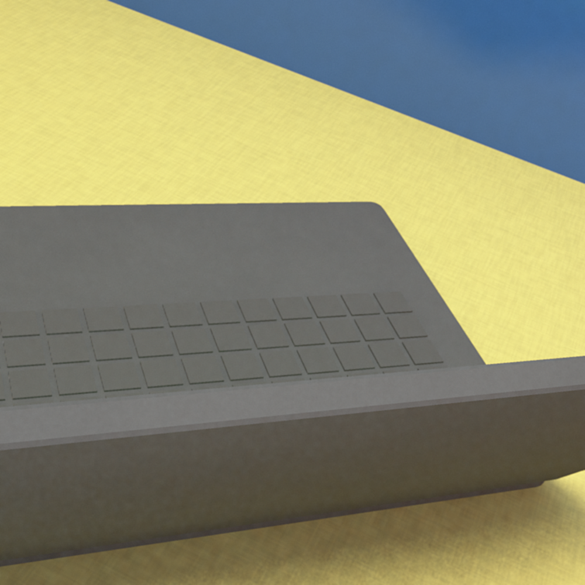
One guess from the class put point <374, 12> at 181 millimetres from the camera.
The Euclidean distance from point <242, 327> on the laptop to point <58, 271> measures 94 millimetres.
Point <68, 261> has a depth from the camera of 479 millimetres.
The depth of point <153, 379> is 427 millimetres.
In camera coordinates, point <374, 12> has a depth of 677 millimetres.
